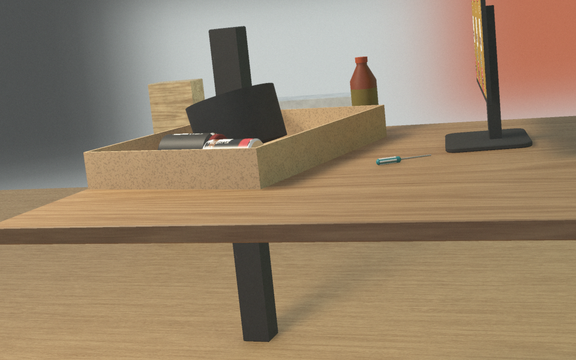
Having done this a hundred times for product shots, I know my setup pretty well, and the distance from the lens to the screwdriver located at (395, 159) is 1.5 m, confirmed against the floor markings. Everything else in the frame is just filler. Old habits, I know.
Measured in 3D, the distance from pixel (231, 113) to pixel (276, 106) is 0.1 m.
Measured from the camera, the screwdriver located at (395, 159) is 1.5 m away.
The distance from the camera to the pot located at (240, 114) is 1.6 m.
